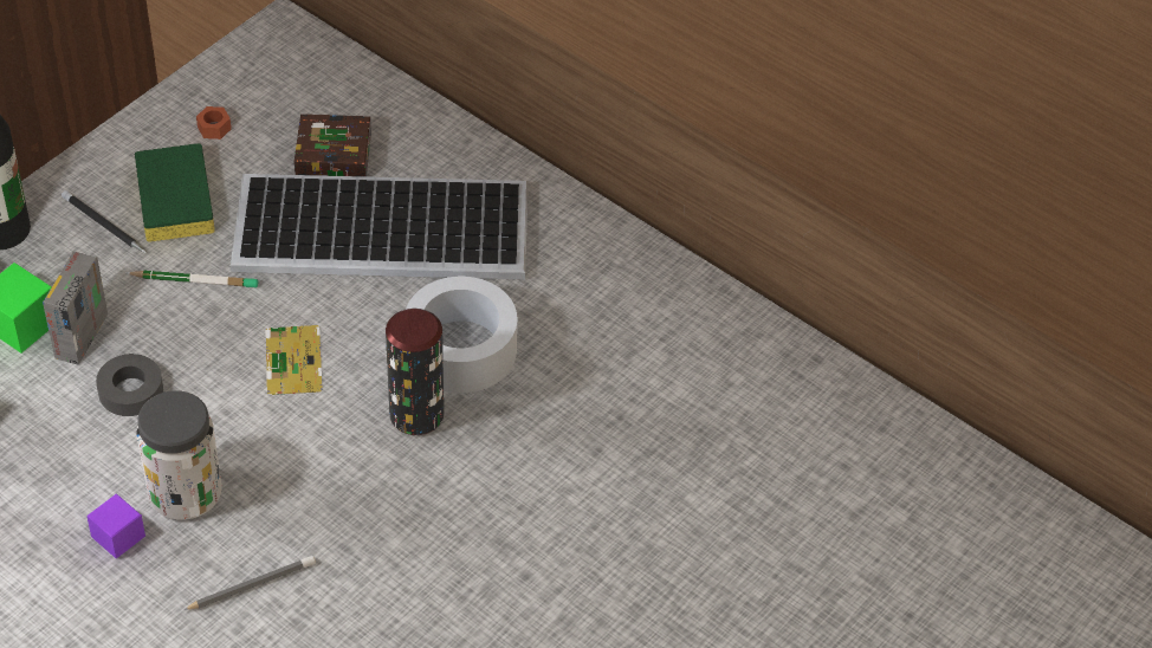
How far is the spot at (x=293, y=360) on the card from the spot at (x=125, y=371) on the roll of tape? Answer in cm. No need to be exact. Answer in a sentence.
From the spot at (x=293, y=360) on the card to the spot at (x=125, y=371) on the roll of tape it is 17 centimetres.
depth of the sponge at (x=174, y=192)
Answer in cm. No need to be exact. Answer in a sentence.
The sponge at (x=174, y=192) is at a depth of 246 centimetres.
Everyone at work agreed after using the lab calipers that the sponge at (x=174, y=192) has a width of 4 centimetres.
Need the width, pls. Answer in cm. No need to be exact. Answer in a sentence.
Measured across, the sponge at (x=174, y=192) comes to 4 centimetres.
